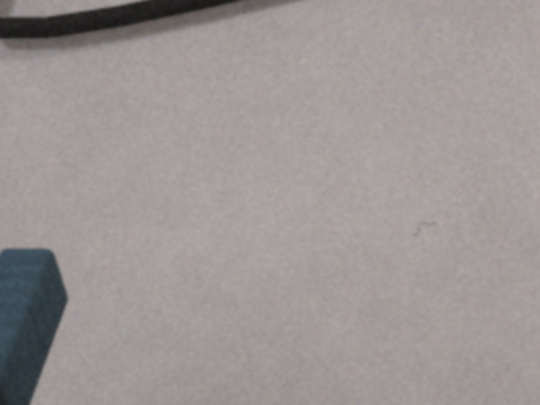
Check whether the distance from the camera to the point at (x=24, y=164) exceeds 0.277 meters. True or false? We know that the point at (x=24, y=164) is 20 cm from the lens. false
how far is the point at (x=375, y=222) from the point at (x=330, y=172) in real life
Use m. 0.015 meters
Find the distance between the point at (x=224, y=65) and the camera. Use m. 0.202 meters
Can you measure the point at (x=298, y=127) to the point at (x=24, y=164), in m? 0.058 meters
